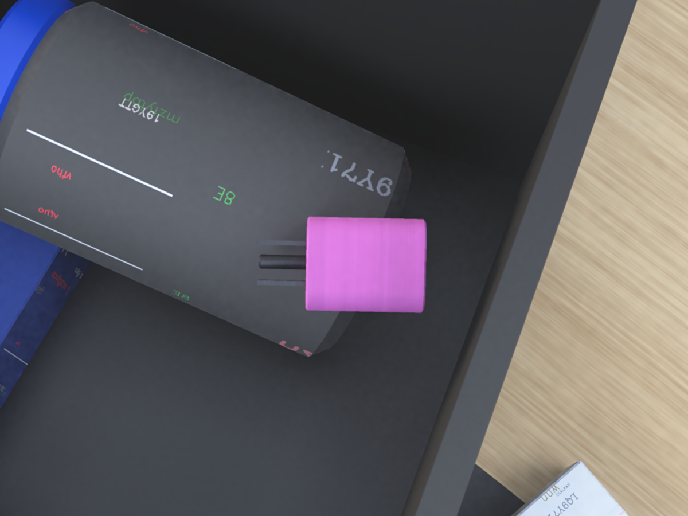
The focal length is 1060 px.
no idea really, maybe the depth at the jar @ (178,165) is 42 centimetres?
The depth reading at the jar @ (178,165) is 35.4 centimetres.
